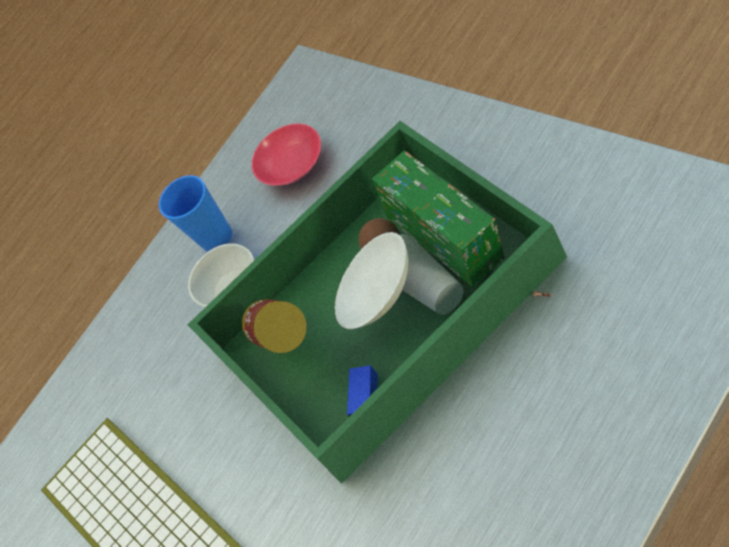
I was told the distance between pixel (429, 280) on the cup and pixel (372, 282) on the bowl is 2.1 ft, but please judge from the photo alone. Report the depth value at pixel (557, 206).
roughly 5.2 ft

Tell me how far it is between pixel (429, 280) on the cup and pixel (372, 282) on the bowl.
roughly 0.3 ft

